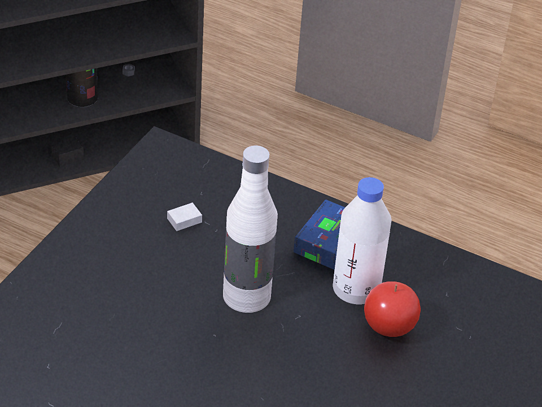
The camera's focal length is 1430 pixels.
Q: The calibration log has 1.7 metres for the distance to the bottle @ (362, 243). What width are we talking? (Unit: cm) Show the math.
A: Depth ≈ 170.0 cm (as stated)
Edge pixels: (339, 237), (387, 243)
Size in the image = √((387 − 339)² + (243 − 237)²) = 48 px
True size = depth × size in the image ÷ focal length = 170.0 × 48 ÷ 1430 = 5.7 cm
